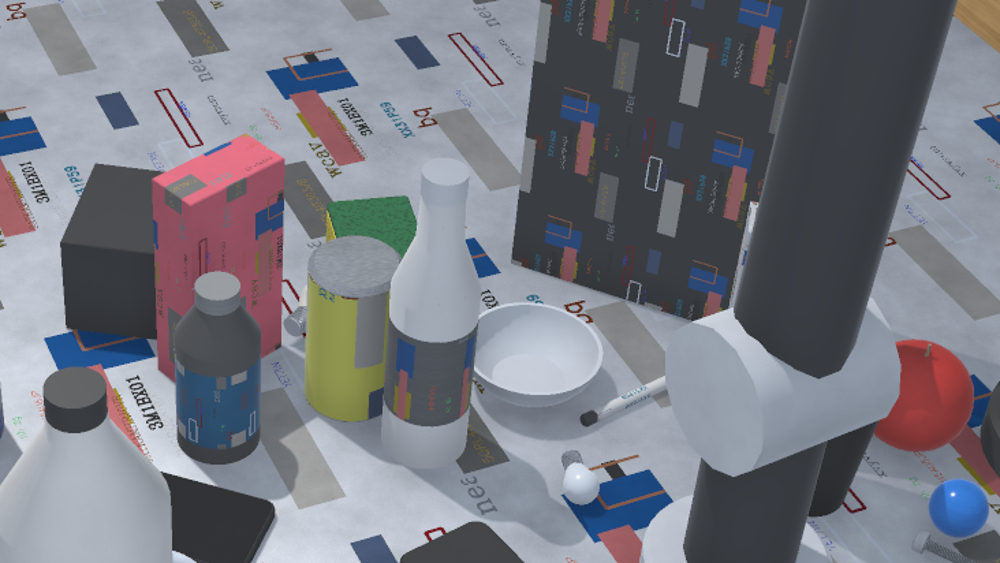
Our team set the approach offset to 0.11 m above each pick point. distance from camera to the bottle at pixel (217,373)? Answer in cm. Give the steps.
Actual size ~ 5.6 cm
Opposite edges: (175, 368), (260, 368)
Size in the image = 260 - 175 = 85 px
Focal length ~ 1950 px
Depth = focal length * actual size / size in the image = 1950 * 5.6 / 85 = 128.5 cm
